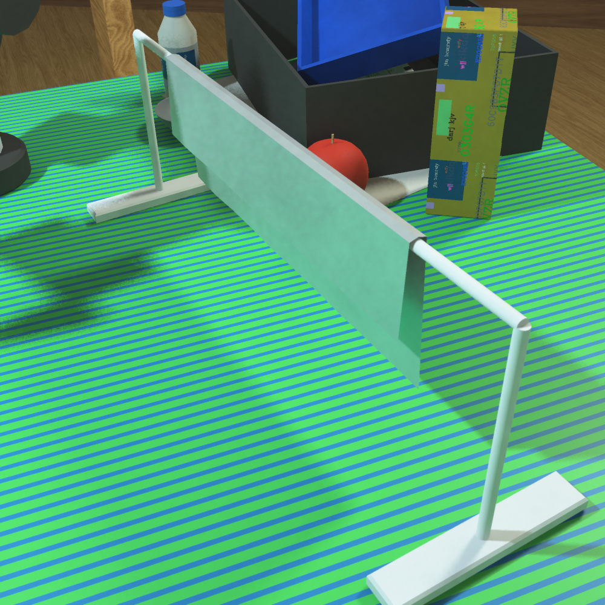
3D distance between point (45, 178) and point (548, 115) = 221.9 cm
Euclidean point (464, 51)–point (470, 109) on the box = 5.7 cm
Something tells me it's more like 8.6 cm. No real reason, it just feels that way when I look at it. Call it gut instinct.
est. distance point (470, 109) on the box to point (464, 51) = 5.7 cm
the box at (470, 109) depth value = 76.9 cm
